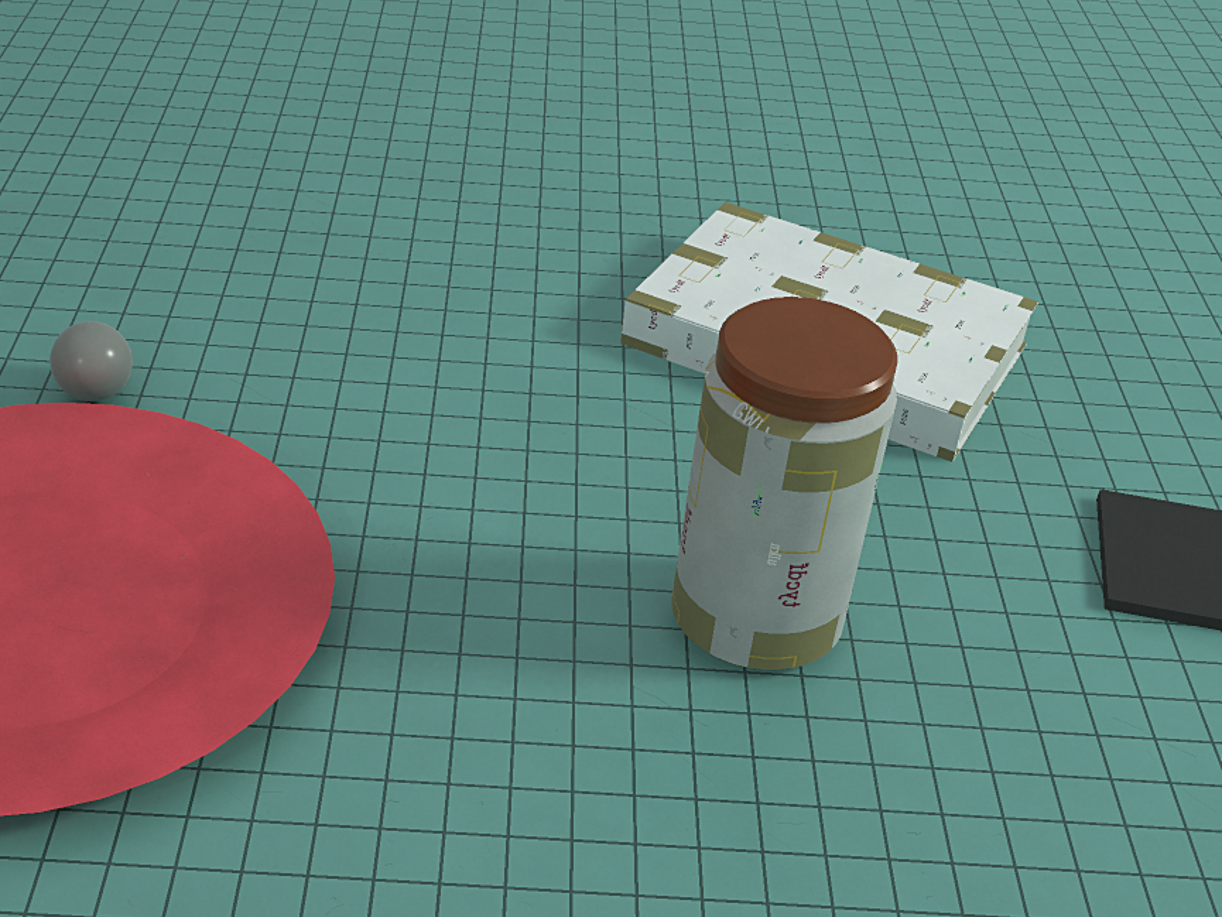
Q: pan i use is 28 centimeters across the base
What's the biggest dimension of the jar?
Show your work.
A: Distance ≈ 71.0 cm
Edge pixels: (735, 665), (821, 300)
Size in pixels = √((821 − 735)² + (665 − 300)²) = 375 px
Focal length ≈ 1710 px
True size = distance × size in pixels / focal length = 71.0 × 375 / 1710 = 15.6 cm
